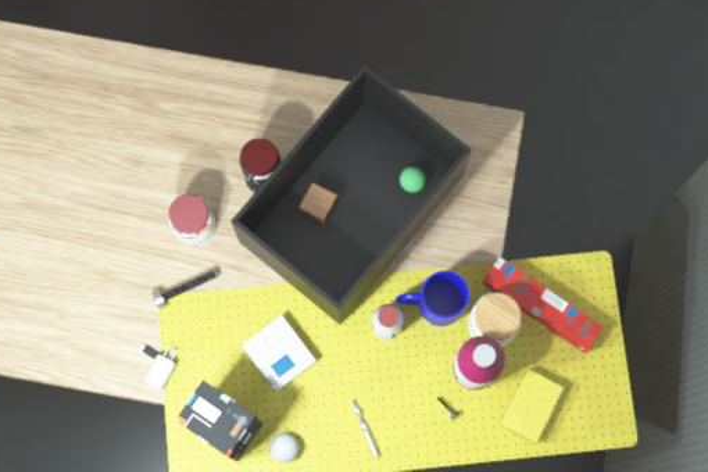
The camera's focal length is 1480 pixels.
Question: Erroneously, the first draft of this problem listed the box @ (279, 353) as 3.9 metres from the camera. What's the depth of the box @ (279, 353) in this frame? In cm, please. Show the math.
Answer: Actual span: about 7.3 cm
Opposite edges: (259, 368), (299, 338)
Span in the image = sqrt((299 - 259)^2 + (368 - 338)^2) = 50 px
Distance from the camera = focal length * actual span / span in the image = 1480 * 7.3 / 50 = 216.1 cm
